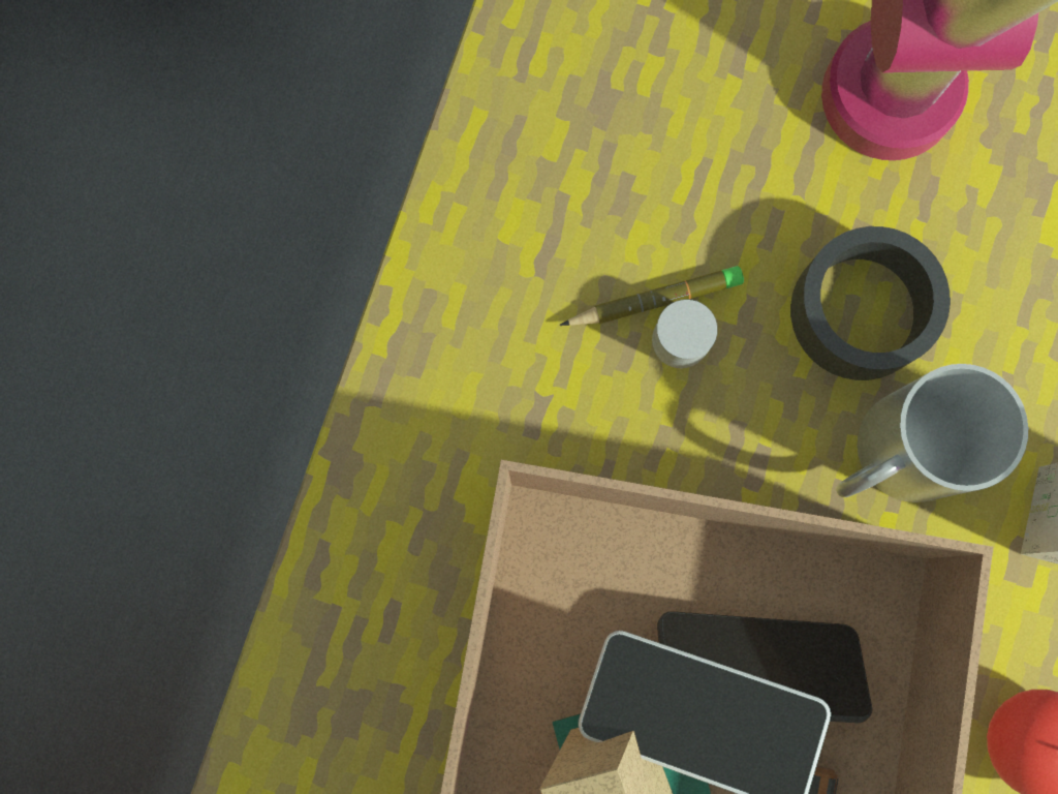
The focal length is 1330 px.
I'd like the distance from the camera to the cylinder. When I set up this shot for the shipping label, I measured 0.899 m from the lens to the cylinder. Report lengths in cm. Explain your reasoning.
Depth = 89.9 cm (as stated)
Answer: 89.9 cm
